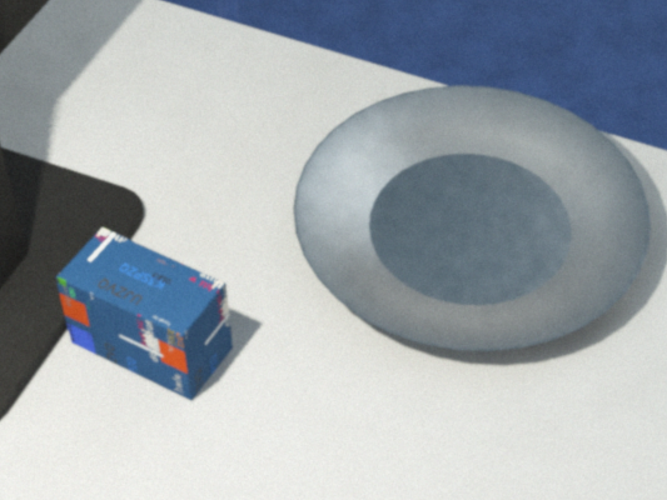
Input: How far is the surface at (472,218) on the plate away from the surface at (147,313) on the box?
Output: 26.1 cm
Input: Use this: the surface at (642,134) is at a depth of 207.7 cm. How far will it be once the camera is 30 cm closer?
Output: 177.7 cm
